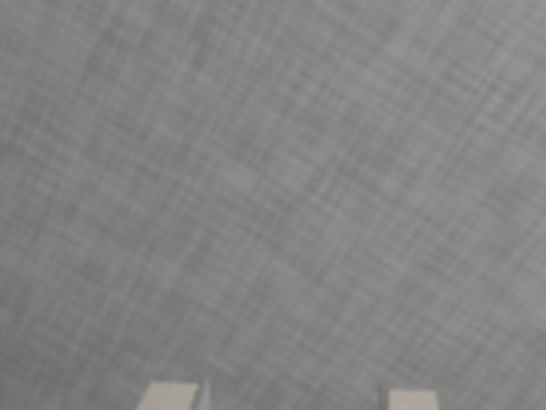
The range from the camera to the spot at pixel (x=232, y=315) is 19.5 centimeters.
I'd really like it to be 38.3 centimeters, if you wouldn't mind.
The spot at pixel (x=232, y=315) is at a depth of 19.5 centimeters.
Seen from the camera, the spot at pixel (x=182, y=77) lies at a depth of 17.1 centimeters.
